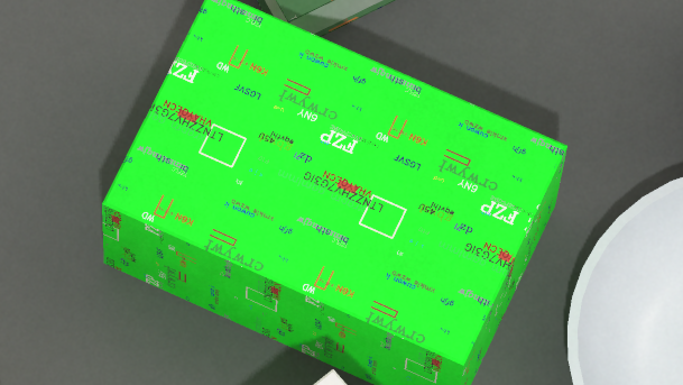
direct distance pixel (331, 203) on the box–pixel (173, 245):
0.05 metres
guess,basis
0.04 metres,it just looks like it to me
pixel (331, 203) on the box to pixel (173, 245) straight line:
0.05 metres
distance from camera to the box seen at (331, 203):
1.53 metres
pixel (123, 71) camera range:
1.6 metres
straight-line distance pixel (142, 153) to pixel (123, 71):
0.07 metres
